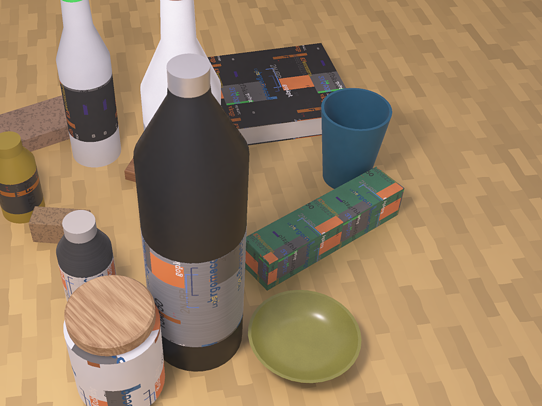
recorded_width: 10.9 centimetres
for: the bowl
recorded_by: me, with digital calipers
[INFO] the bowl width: 10.9 centimetres
